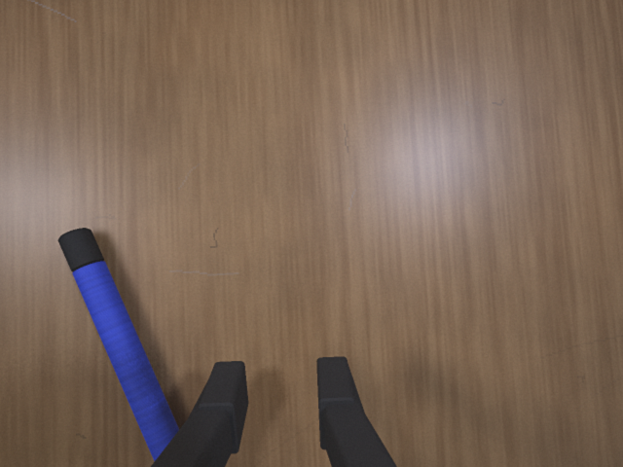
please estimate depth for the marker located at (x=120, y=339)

14.2 centimeters

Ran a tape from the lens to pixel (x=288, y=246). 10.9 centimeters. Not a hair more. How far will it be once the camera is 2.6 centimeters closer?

8.3 centimeters

